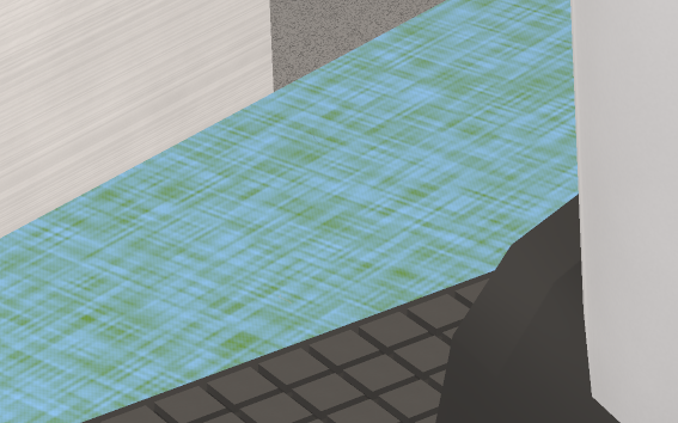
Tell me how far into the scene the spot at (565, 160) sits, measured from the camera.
104.1 cm.

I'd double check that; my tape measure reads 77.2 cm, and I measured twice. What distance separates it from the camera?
77.2 cm.

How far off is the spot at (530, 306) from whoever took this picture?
44.2 cm.

